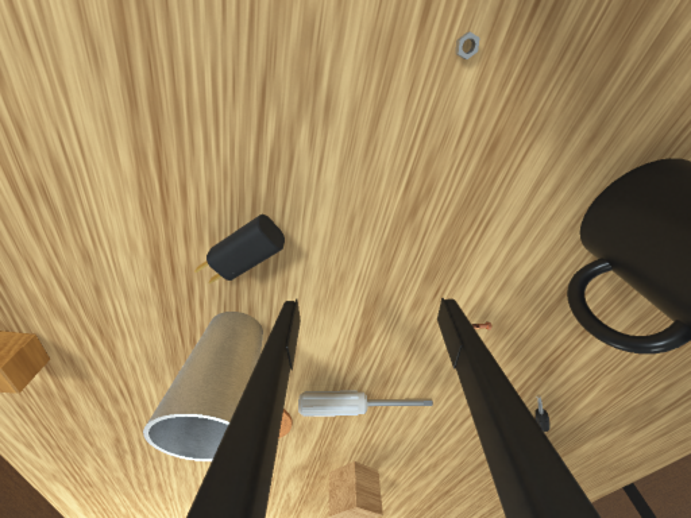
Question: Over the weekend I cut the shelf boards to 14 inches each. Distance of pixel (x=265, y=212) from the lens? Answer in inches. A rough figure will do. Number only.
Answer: 8

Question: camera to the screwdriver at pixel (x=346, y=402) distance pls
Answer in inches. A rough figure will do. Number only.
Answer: 12

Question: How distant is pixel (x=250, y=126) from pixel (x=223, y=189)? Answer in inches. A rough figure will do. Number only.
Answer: 2

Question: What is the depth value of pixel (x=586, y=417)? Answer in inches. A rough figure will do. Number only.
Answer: 15

